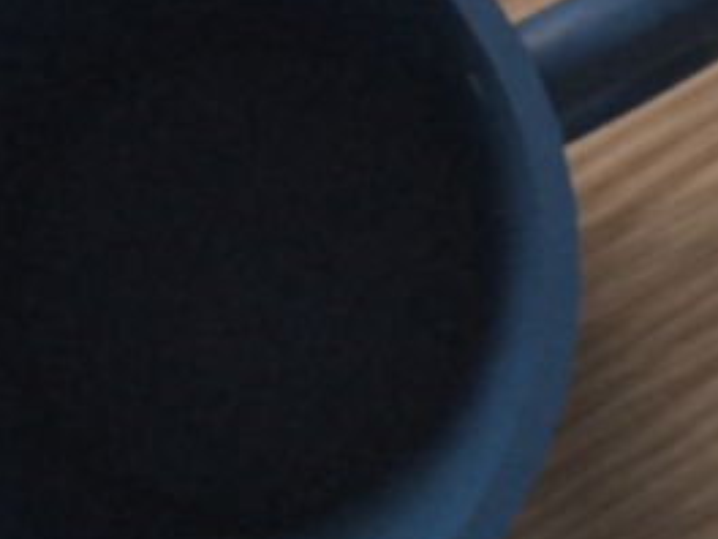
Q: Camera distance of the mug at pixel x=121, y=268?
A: 19cm.
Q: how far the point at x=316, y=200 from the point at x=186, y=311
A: 2.7cm.
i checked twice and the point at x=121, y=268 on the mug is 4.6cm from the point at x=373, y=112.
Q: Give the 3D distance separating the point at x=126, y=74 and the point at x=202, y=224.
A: 2.6cm.
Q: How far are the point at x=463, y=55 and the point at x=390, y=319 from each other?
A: 8.3cm.
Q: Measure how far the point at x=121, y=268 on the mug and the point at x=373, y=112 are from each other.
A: 4.6cm.
